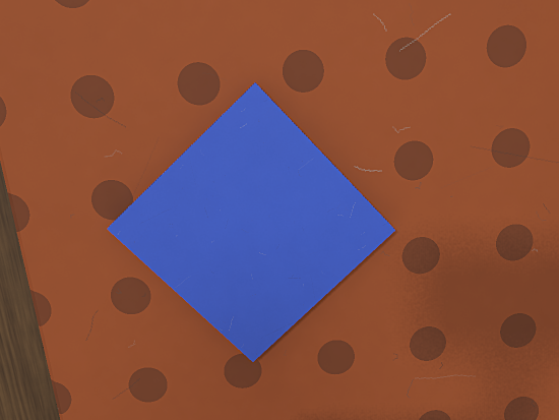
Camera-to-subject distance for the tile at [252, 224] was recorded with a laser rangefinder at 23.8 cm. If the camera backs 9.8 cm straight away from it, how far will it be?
33.6 cm
